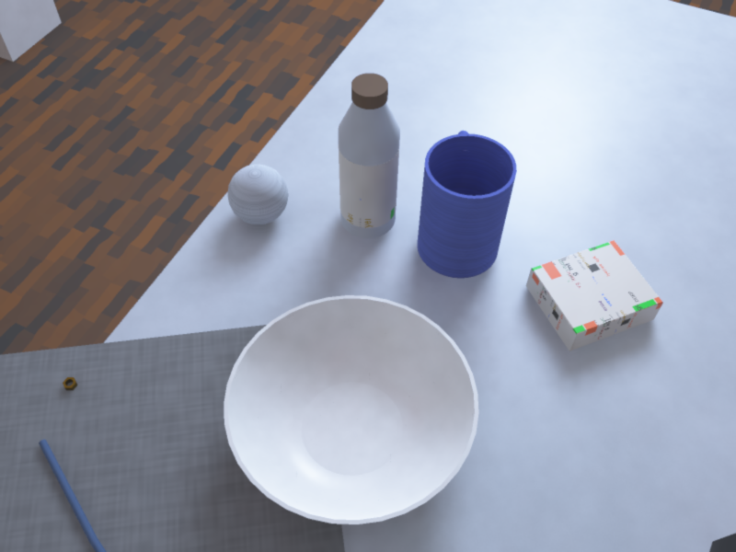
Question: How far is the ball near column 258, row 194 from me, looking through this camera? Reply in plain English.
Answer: The camera sees the ball near column 258, row 194 at a depth of 0.685 m.

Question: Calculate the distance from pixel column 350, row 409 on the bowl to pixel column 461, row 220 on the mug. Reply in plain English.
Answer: Measured in 3D, the distance from pixel column 350, row 409 on the bowl to pixel column 461, row 220 on the mug is 0.18 m.

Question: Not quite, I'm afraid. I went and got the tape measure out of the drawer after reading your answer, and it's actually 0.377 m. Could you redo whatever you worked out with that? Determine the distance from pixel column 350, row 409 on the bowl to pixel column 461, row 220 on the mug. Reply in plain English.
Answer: The 3D distance between pixel column 350, row 409 on the bowl and pixel column 461, row 220 on the mug comes to 0.377 m.

